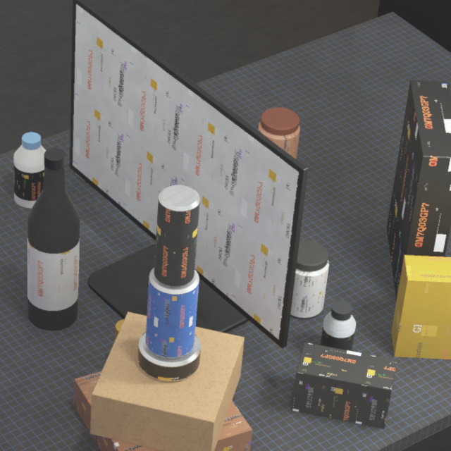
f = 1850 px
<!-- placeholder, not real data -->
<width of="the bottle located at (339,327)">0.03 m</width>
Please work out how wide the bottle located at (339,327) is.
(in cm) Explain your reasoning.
Distance from the camera ≈ 269.4 cm
Opposite edges: (323, 322), (354, 327)
Size in the image = √((354 - 323)² + (327 - 322)²) = 31 px
Physical size = distance from the camera × size in the image / focal length = 269.4 × 31 / 1850 = 4.5 cm
